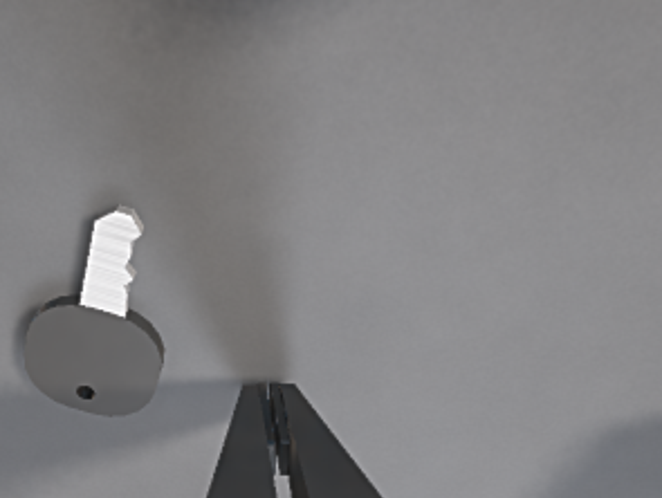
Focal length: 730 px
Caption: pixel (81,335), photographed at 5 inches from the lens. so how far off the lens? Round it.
The distance from the camera to pixel (81,335) is 5 inches.
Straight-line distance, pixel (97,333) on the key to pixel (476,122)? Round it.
Straight-line distance, pixel (97,333) on the key to pixel (476,122): 3 inches.
